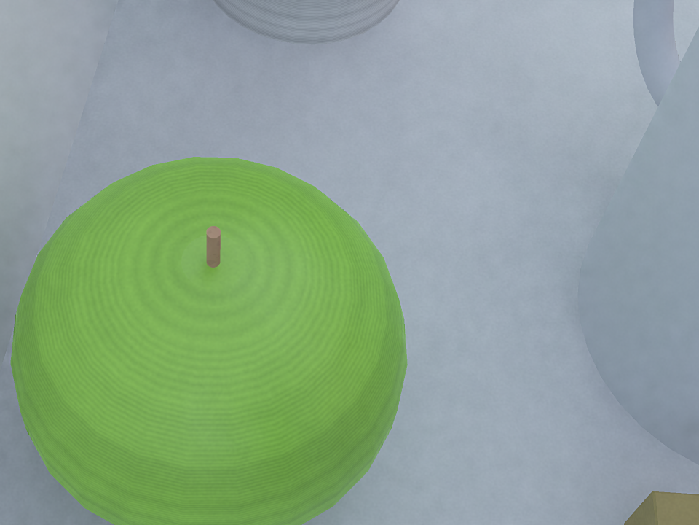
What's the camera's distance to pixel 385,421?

around 24.7 centimeters

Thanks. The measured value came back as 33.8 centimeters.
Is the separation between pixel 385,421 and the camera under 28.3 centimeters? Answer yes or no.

no

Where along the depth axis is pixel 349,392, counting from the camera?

around 31.8 centimeters

